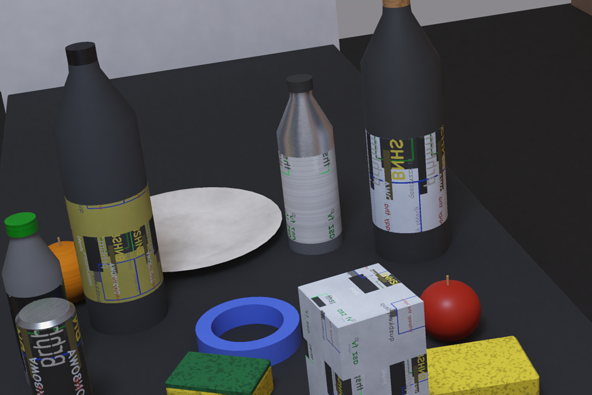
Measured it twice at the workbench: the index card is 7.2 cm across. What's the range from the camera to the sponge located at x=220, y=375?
It's about 104.3 cm away.
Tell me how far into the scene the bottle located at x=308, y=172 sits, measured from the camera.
It's about 128.4 cm away.
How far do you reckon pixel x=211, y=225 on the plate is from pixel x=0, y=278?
Looks like 26.9 cm.
